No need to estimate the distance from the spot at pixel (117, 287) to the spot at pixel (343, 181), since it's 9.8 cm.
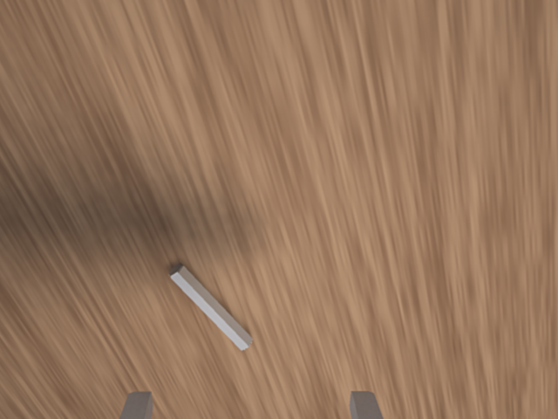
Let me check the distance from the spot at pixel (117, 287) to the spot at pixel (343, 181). 9.8 cm
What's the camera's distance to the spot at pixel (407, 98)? 16 cm
